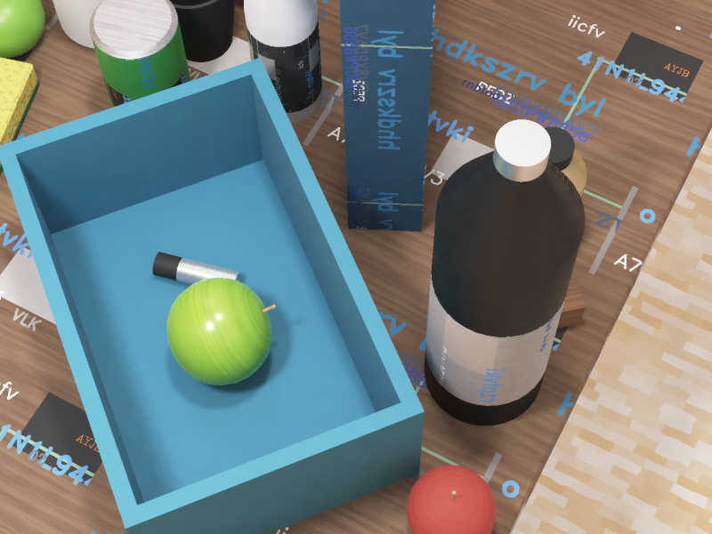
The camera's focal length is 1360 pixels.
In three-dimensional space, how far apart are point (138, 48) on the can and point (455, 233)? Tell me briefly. The distance is about 33.6cm.
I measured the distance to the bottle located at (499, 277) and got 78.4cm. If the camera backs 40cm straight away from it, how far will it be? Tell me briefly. That comes to 118.4cm.
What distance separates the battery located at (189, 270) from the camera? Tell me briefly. The camera is 103cm from the battery located at (189, 270).
